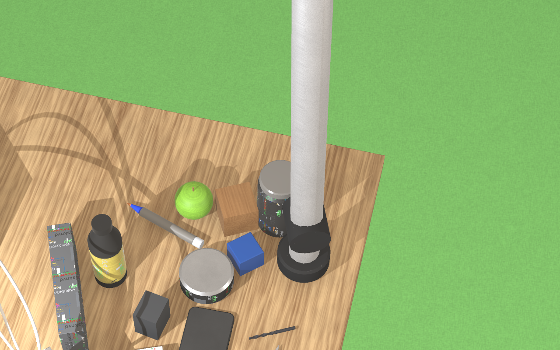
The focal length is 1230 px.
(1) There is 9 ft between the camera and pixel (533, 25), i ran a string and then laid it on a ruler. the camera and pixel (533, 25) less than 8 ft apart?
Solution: no
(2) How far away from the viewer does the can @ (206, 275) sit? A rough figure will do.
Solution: 5 ft
